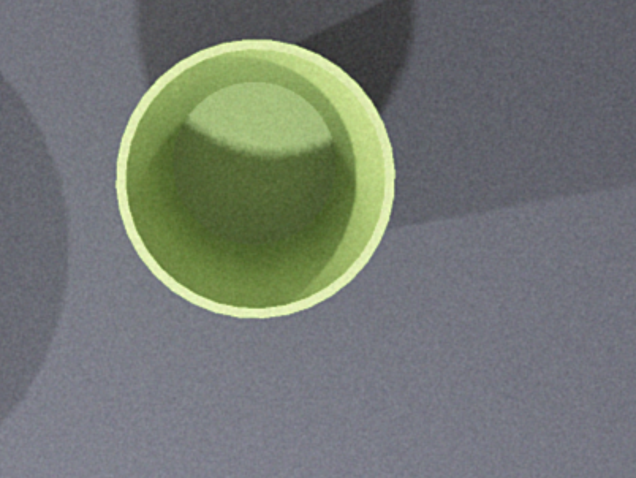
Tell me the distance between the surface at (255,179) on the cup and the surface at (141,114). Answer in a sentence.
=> Between the surface at (255,179) on the cup and the surface at (141,114), the distance is 0.4 ft.
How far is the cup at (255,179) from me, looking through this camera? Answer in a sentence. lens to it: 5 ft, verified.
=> The camera is separated from the cup at (255,179) by 5 ft.
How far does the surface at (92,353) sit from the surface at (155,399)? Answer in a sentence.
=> The straight-line distance between the surface at (155,399) and the surface at (92,353) is 0.1 ft.
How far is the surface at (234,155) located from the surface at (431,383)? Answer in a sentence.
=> A straight line from the surface at (234,155) to the surface at (431,383) would be 0.4 ft long.
